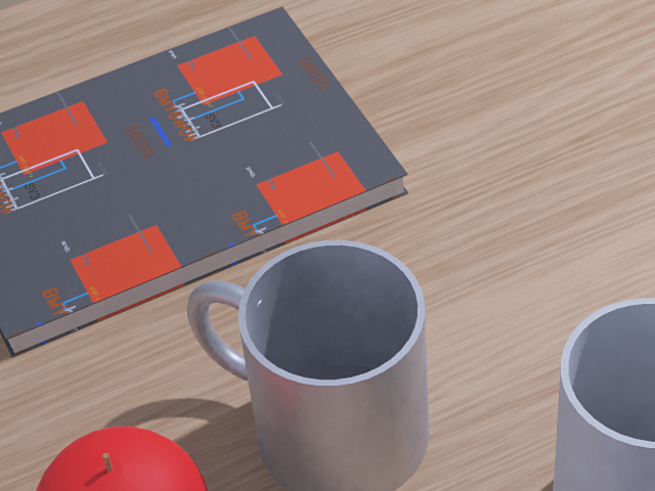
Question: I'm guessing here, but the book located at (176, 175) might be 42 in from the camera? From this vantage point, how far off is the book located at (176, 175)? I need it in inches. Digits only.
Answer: 36.3

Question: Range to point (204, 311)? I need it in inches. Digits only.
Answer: 31.6

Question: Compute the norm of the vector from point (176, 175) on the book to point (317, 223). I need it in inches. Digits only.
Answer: 3.1

